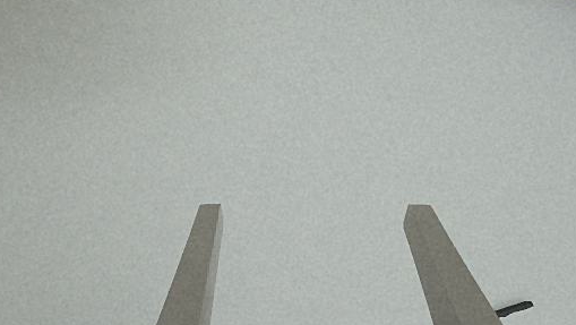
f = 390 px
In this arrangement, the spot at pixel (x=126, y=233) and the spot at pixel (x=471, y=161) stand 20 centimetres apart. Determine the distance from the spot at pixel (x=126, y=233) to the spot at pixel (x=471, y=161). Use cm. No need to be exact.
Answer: 20 centimetres.
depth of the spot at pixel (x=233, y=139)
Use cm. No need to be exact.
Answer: Roughly 20 centimetres.
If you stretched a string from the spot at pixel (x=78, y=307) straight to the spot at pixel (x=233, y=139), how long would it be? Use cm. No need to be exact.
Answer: Roughly 20 centimetres.
